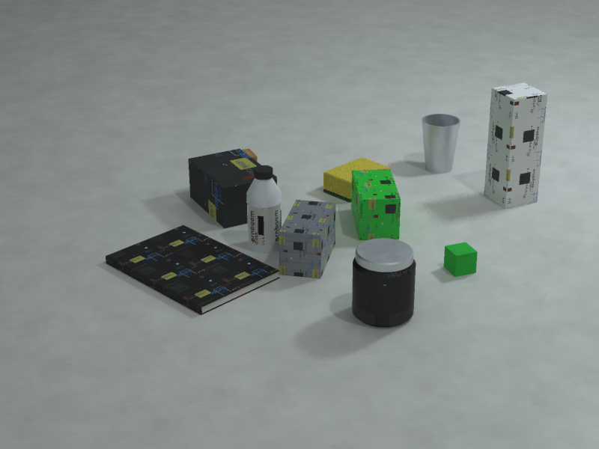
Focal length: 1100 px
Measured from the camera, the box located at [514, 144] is 188 centimeters away.
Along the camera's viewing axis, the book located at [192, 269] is 171 centimeters out.
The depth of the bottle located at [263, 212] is 175 centimeters.
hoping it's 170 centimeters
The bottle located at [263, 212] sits 175 centimeters from the camera.
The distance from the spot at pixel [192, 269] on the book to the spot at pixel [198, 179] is 26 centimeters.
